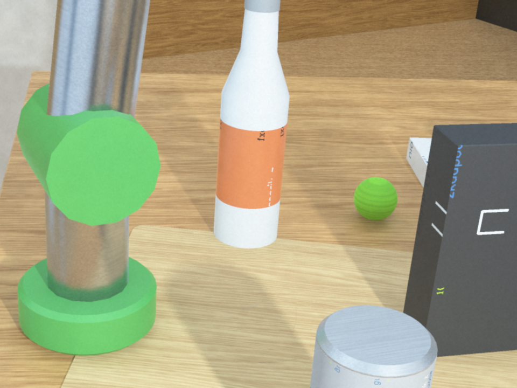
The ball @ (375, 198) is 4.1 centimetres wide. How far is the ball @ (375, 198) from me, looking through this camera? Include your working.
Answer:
True span = 4.1 cm (given)
Edge pixels: (354, 198), (397, 198)
Span in the image = 397 - 354 = 43 px
Focal length ~ 900 px
Depth = focal length * true span / span in the image = 900 * 4.1 / 43 = 85.8 cm
